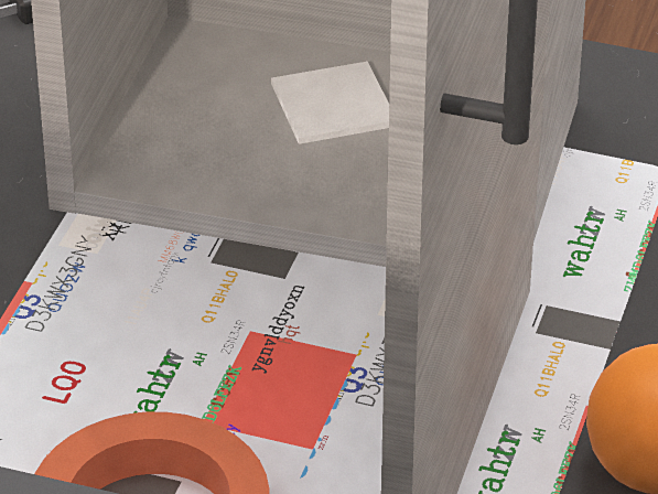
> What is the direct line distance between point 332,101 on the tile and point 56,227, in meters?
0.17 m
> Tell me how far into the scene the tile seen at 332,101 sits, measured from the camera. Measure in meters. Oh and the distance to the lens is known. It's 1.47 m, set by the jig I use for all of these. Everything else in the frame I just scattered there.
1.47 m
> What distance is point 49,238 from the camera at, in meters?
1.41 m
